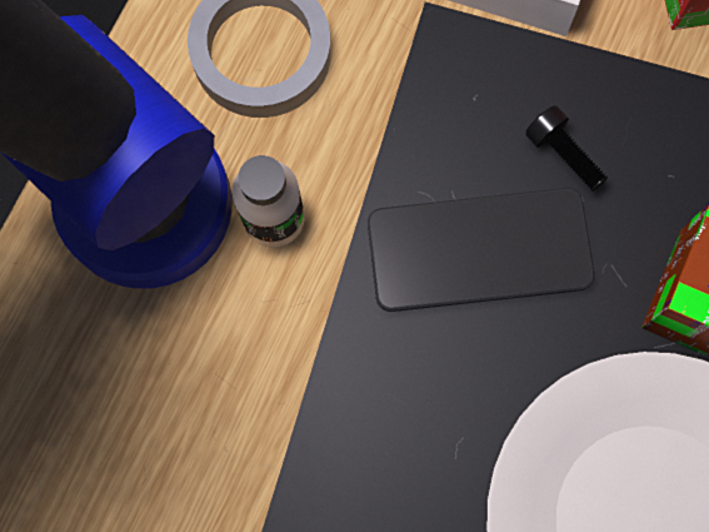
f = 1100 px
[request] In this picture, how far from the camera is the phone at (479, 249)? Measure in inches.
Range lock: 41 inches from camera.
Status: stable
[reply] 41 inches
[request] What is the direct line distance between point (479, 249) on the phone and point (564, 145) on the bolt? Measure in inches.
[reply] 5 inches
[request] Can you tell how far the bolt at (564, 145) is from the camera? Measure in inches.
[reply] 41.2 inches
